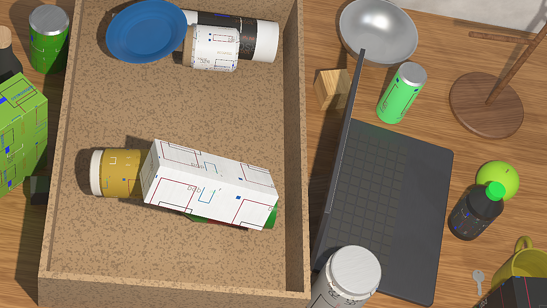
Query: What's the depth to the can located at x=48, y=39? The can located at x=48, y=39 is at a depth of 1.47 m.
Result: Measured from the camera, the can located at x=48, y=39 is 1.47 m away.
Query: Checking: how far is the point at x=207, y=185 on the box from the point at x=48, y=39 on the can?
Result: Taking depth into account, the point at x=207, y=185 on the box and the point at x=48, y=39 on the can are 0.4 m apart.
